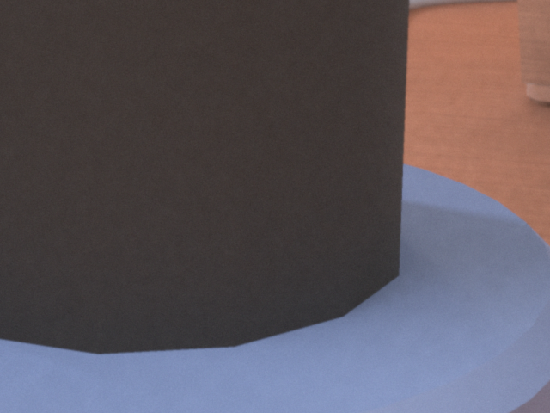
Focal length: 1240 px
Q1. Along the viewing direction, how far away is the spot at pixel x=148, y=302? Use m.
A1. about 0.131 meters

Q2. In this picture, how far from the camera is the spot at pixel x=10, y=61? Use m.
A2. about 0.125 meters

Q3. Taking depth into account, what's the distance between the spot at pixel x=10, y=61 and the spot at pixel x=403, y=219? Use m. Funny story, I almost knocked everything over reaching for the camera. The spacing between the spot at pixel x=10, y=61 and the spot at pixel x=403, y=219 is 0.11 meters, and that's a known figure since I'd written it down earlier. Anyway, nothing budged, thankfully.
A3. 0.11 meters

